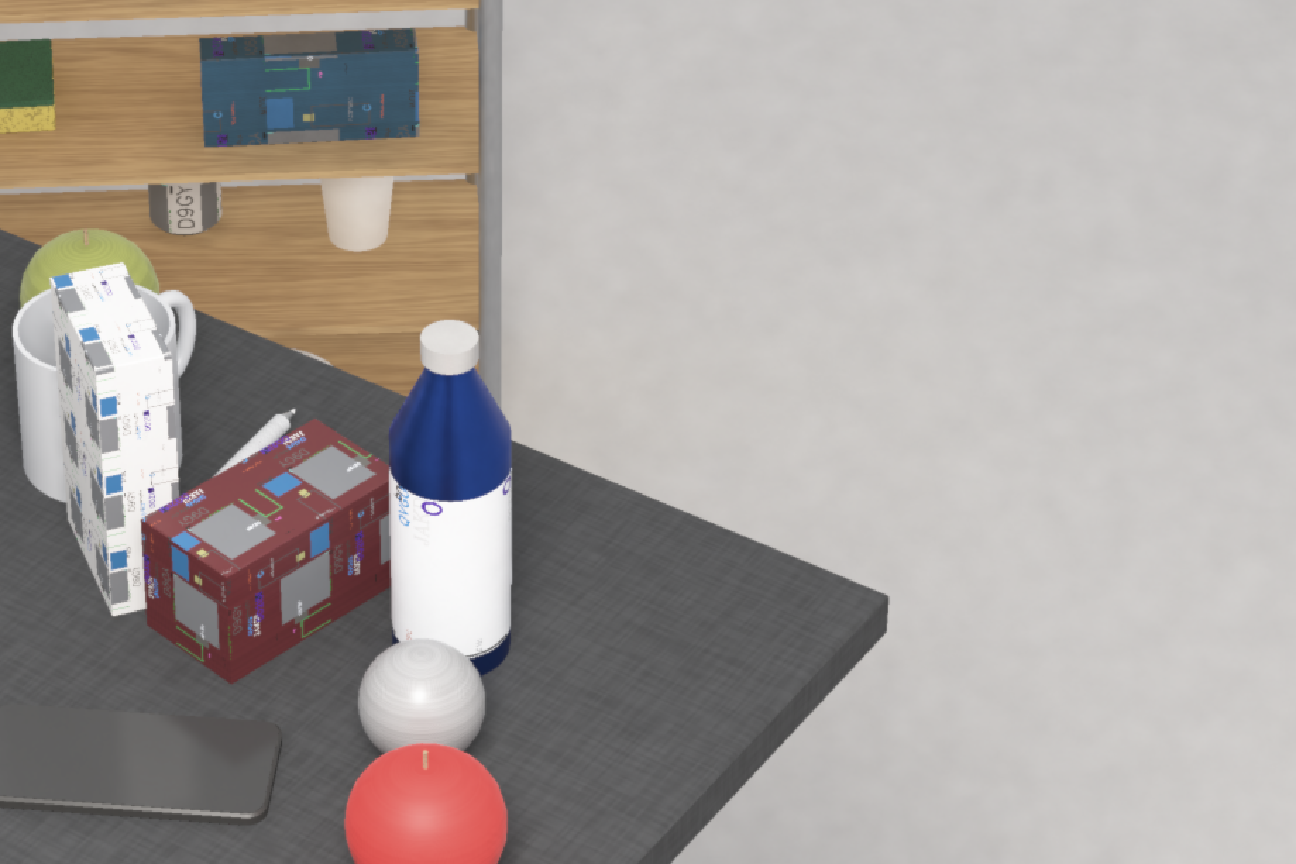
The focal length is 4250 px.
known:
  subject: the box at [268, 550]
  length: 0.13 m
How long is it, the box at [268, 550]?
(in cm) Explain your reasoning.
Actual size: about 13.0 cm, as given
No estimate is needed, so the answer is 13.0 cm.
